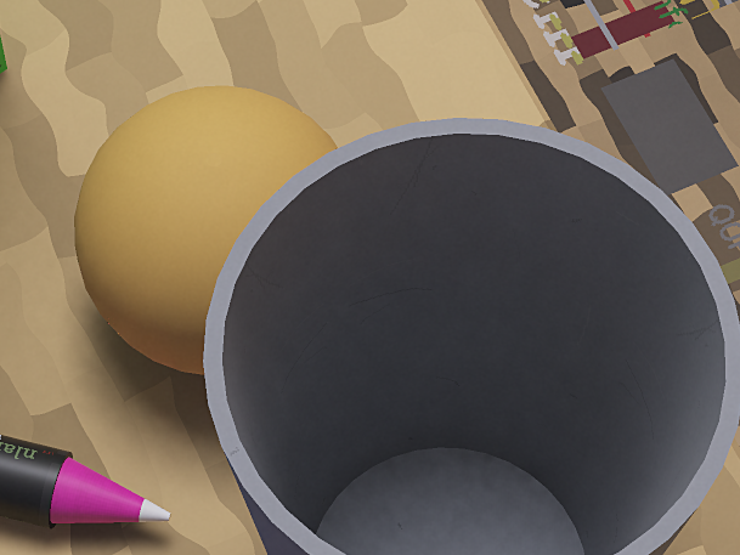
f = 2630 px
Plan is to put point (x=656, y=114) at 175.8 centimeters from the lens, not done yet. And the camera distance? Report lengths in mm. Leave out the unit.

1438

